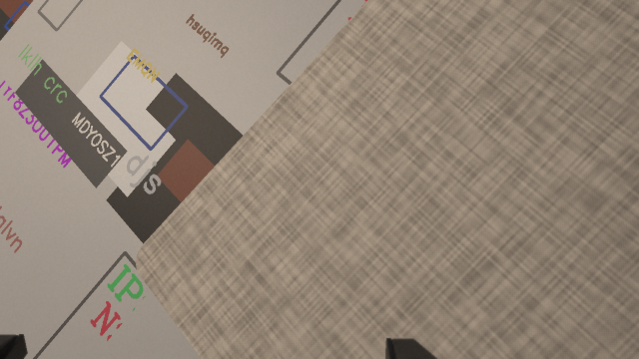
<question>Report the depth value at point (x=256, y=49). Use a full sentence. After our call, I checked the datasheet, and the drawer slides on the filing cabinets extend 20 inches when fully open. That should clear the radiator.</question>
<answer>The z-distance from the camera to point (x=256, y=49) is 10 inches.</answer>
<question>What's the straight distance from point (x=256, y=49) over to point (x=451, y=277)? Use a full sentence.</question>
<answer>From point (x=256, y=49) to point (x=451, y=277) it is 5 inches.</answer>
